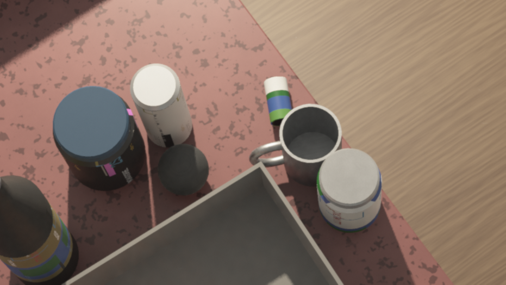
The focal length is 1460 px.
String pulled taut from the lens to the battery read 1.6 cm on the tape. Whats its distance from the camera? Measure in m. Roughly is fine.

1.6 cm can't be right. It looks like about 1.6m.

